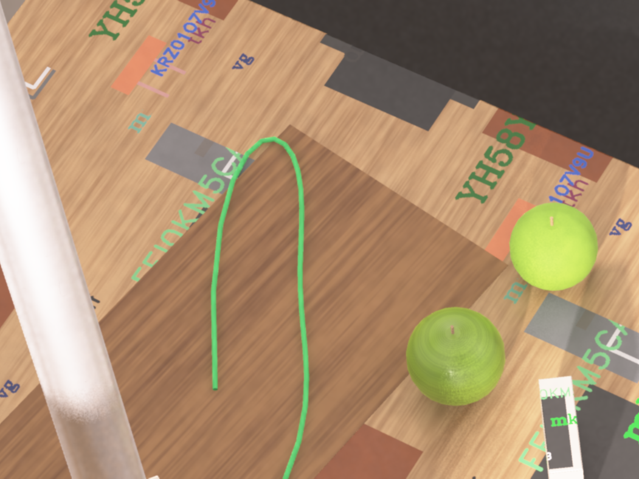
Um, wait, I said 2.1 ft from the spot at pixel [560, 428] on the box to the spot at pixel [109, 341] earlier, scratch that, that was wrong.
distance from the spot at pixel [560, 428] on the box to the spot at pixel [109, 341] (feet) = 1.3
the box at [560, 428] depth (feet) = 8.8
